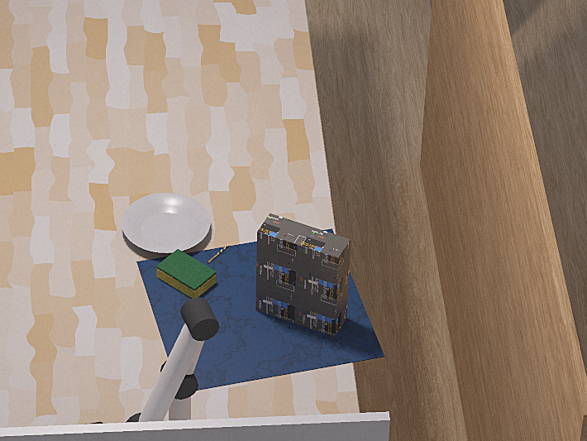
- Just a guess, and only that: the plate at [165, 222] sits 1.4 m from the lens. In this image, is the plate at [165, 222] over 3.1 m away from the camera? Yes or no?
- yes
